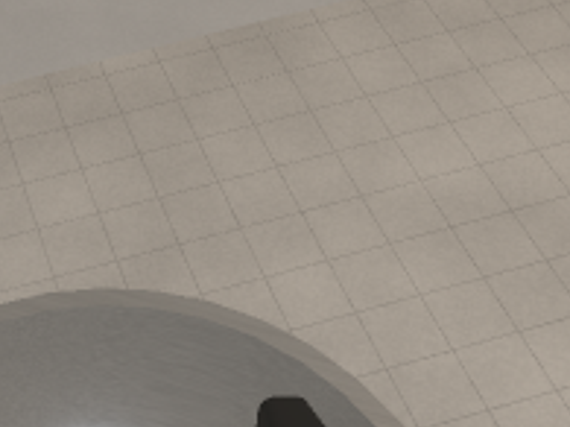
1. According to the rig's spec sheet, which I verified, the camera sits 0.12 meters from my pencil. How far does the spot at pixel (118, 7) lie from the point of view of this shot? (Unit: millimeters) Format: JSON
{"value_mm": 245}
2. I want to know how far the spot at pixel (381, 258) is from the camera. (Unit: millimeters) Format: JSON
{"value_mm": 203}
